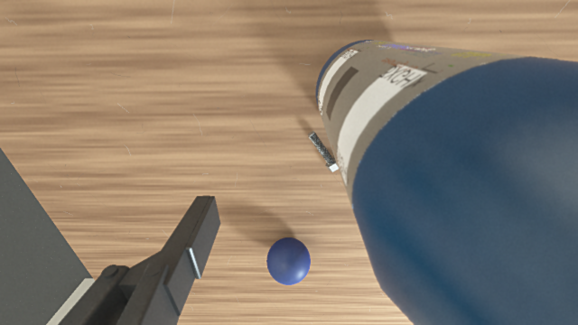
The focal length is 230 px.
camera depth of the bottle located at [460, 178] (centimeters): 3.1
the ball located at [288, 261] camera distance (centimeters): 18.9
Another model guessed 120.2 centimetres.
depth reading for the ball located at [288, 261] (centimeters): 18.9
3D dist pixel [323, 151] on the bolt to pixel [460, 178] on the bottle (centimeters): 13.6
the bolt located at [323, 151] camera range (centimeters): 16.7
